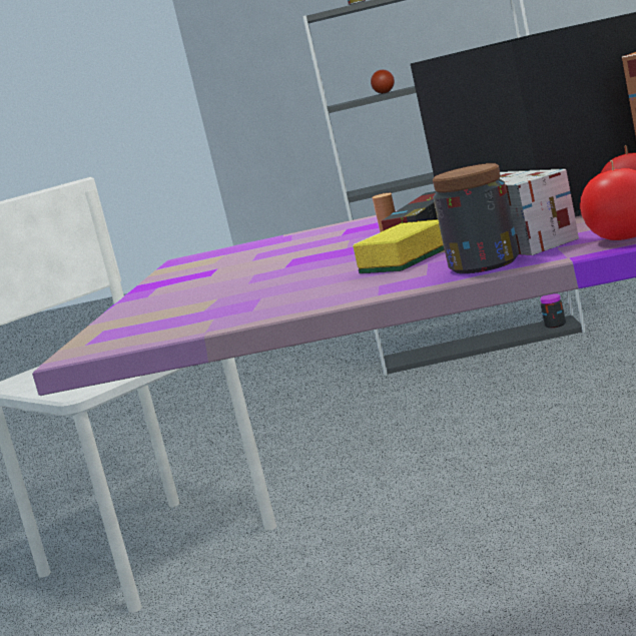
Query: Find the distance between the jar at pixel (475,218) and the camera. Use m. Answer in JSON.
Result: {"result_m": 1.106}
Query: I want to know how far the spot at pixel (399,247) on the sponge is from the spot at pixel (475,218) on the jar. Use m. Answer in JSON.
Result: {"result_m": 0.138}
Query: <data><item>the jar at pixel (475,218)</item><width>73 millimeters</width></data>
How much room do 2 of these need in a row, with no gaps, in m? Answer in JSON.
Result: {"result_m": 0.146}
